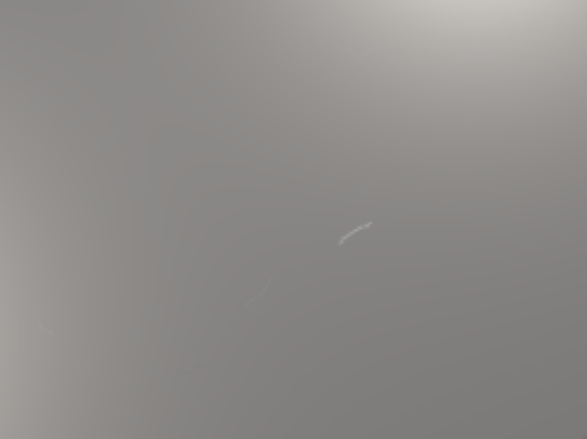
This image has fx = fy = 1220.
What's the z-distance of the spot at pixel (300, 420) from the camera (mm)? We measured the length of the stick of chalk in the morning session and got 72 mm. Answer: 355
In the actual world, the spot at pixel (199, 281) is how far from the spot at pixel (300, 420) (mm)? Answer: 51
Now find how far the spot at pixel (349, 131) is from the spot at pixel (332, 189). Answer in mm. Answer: 17
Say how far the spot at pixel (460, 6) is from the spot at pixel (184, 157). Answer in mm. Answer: 84
